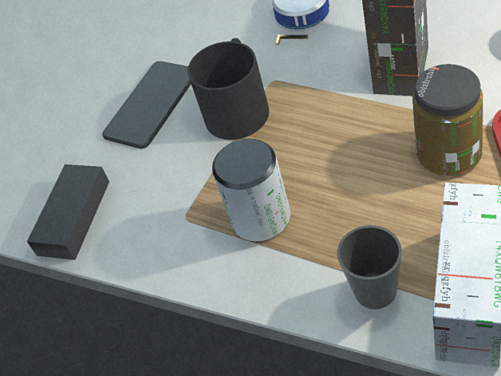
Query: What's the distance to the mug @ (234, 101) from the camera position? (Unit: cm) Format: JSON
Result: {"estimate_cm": 103.4}
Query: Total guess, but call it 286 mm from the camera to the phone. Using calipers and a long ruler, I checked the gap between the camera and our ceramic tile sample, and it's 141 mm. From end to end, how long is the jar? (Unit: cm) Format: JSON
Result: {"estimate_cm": 13.4}
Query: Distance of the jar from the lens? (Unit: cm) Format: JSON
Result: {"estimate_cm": 89.8}
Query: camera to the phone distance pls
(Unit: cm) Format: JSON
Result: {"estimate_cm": 115.4}
